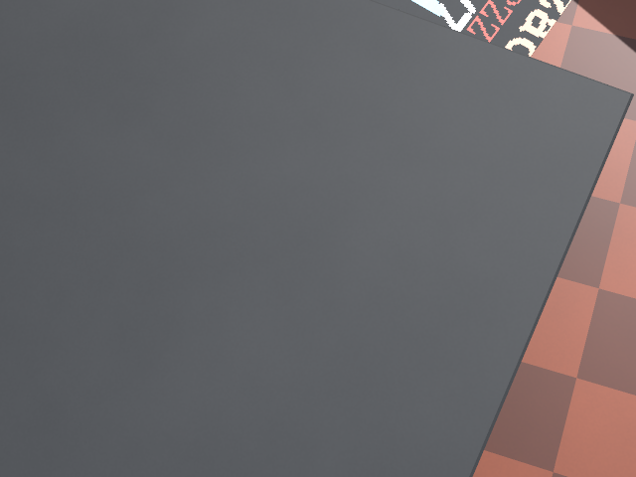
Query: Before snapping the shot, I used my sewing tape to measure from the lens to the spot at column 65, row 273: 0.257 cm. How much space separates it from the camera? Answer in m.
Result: Roughly 0.257 meters. The 0.257 cm figure must have the wrong number or unit.
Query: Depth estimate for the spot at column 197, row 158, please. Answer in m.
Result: 0.263 meters
